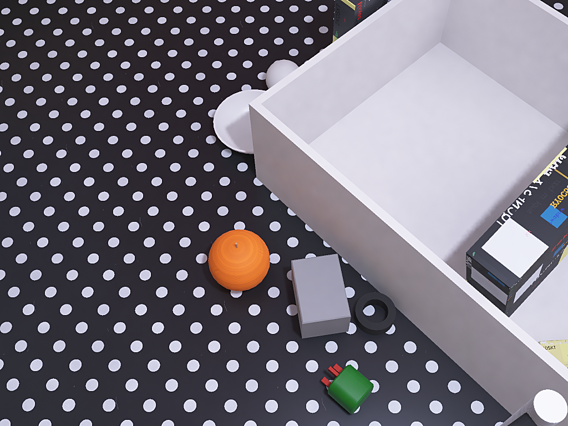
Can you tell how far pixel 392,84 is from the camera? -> About 105.3cm.
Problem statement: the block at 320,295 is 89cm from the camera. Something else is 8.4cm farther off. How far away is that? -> 97.4cm.
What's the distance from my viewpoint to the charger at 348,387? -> About 84.8cm.
